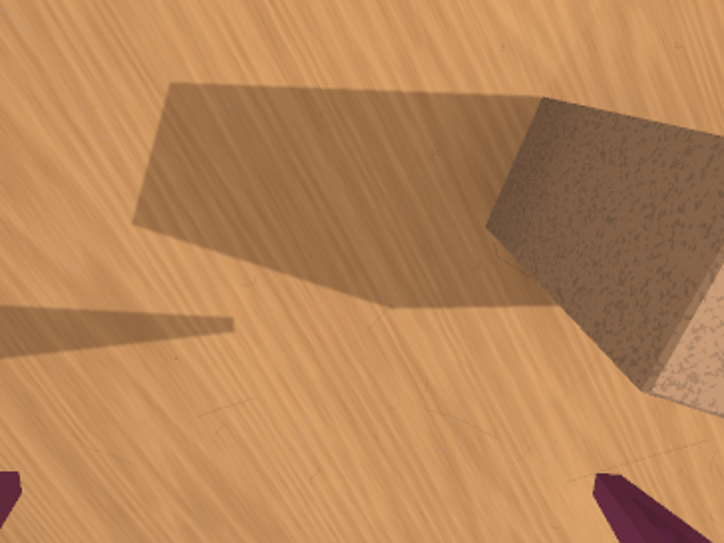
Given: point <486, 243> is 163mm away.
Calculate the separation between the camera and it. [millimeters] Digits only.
163
